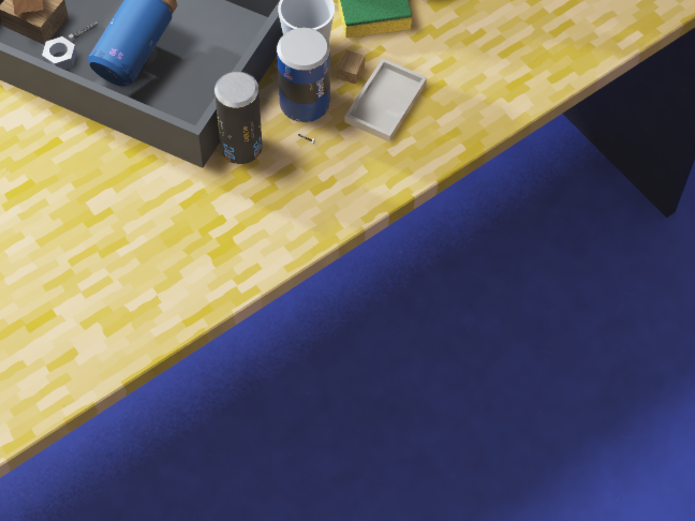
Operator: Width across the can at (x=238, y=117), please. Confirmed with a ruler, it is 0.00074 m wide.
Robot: It looks closer to 0.05 m, so I'd double-check that 0.00074 m.
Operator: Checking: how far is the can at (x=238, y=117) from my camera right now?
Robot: 1.8 m
